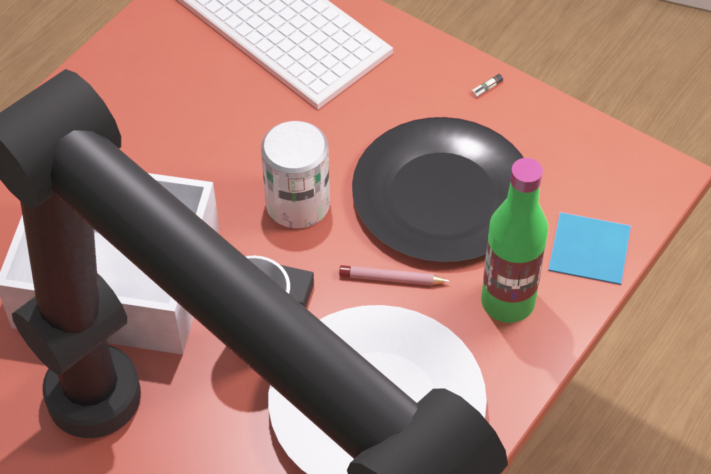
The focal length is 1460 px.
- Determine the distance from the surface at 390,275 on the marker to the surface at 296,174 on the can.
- ~0.5 ft
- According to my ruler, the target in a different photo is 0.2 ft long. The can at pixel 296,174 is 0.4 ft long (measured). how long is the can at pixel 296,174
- 0.4 ft
